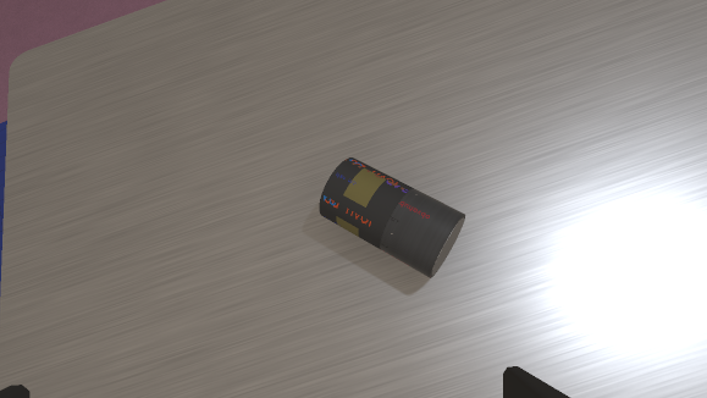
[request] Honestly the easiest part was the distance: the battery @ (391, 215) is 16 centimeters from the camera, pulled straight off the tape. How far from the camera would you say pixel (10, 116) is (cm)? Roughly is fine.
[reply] 24
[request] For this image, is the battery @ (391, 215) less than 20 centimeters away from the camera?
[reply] yes
